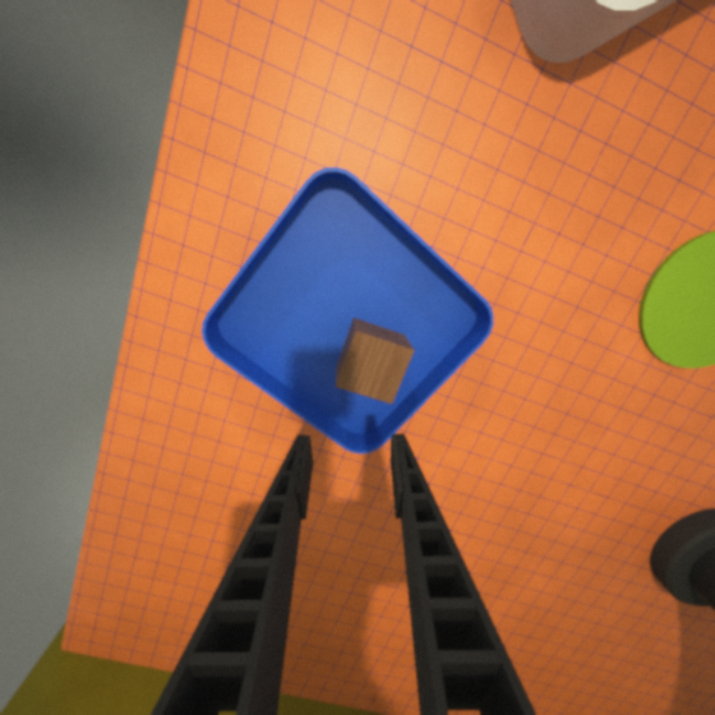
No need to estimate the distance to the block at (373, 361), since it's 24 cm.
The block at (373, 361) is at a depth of 24 cm.
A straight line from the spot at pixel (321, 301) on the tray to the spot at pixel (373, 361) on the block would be 6.3 cm long.
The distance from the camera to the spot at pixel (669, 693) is 43.4 cm.
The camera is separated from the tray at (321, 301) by 26.7 cm.
